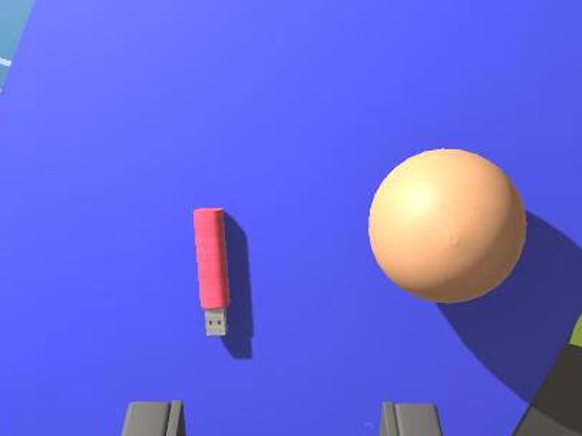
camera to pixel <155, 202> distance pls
Looks like 314 mm.
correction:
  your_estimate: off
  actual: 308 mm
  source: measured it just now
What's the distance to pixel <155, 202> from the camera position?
It's 308 mm away.
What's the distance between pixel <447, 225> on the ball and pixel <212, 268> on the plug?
102 mm
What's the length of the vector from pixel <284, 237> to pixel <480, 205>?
It comes to 91 mm.
